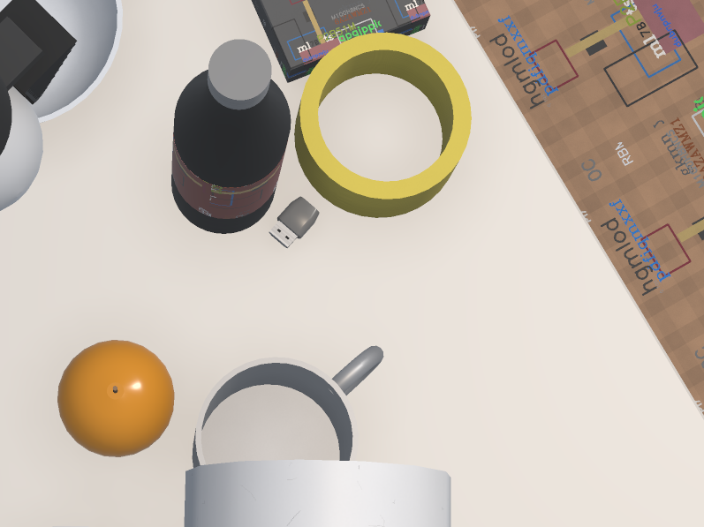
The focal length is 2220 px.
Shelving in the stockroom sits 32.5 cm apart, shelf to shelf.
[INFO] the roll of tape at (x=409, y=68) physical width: 9.5 cm
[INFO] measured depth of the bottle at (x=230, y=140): 110.3 cm
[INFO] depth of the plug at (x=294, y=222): 126.2 cm
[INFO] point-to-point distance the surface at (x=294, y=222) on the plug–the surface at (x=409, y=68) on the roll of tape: 11 cm
